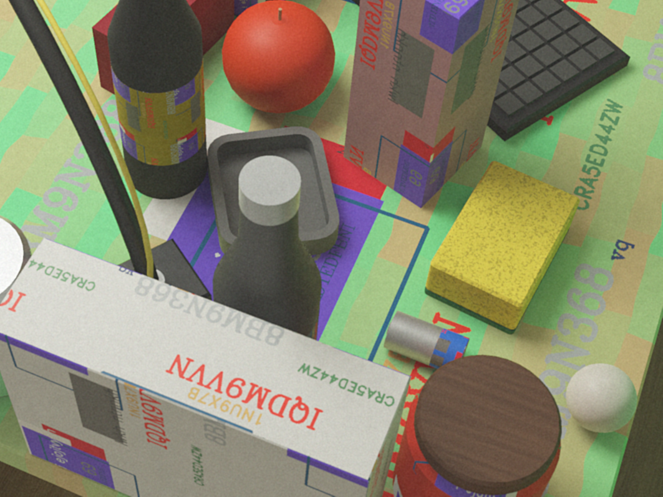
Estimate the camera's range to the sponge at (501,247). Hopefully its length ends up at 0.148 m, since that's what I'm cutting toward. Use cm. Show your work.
True size ~ 10.6 cm
Edge pixels: (464, 312), (535, 179)
Apparent size = sqrt((535 - 464)**2 + (312 - 179)**2) = 151 px
Focal length ~ 1190 px
Depth = focal length * true size / apparent size = 1190 * 10.6 / 151 = 83.5 cm
